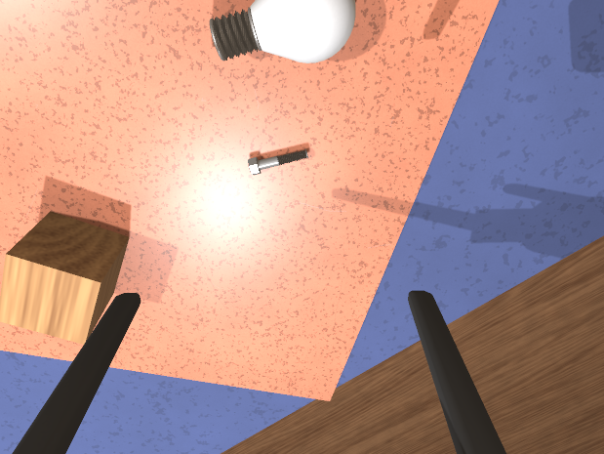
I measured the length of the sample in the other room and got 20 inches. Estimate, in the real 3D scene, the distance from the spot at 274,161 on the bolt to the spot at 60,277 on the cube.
~4.5 inches

